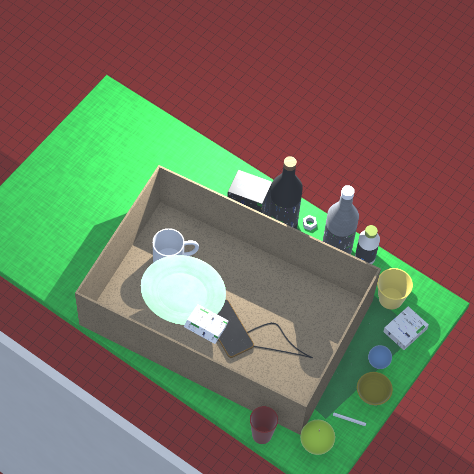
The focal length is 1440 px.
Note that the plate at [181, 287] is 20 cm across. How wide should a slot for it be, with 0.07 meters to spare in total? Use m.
0.27 meters
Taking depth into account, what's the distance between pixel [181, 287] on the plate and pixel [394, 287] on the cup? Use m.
0.54 meters
